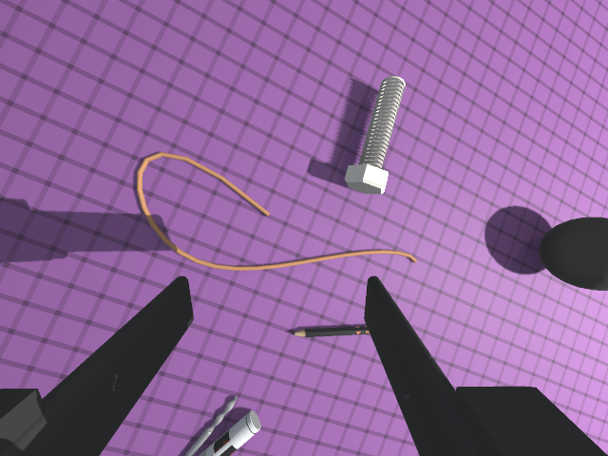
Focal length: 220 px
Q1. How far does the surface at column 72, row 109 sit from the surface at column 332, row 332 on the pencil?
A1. 10 inches.

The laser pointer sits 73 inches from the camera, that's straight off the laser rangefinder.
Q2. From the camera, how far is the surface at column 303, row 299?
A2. 8 inches.

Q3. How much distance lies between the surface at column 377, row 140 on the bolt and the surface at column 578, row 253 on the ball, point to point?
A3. 8 inches.

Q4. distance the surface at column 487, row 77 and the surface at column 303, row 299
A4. 11 inches.

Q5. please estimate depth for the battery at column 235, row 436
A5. 7 inches.

